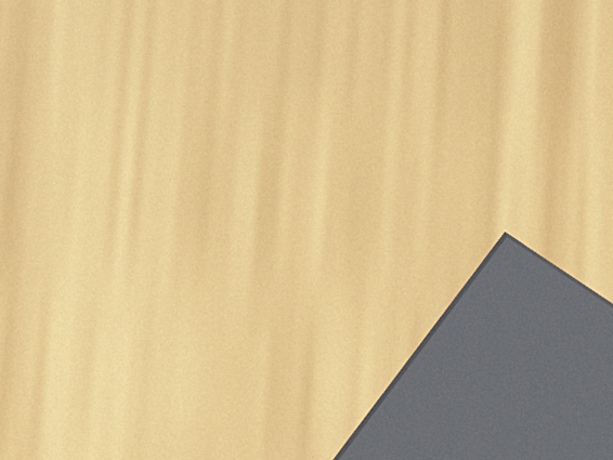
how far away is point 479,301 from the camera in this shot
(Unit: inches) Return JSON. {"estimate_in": 22.1}
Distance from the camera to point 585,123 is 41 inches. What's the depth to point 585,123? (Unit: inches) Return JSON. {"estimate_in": 41}
